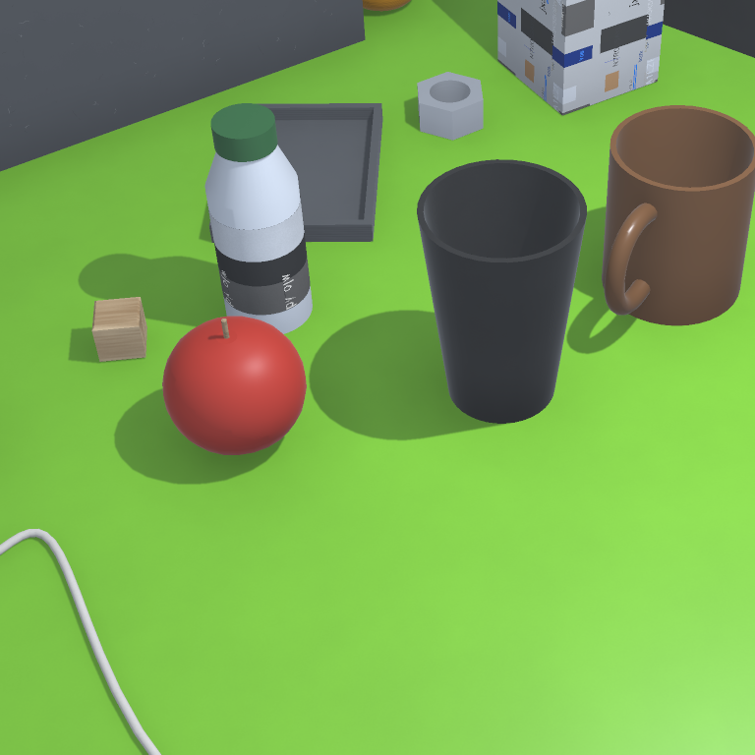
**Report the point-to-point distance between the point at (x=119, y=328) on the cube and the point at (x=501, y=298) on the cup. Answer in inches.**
8.2 inches

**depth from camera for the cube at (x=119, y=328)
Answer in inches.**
28.5 inches

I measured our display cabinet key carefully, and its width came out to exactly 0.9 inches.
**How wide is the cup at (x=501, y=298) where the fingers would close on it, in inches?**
2.6 inches

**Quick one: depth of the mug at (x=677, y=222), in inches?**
28 inches

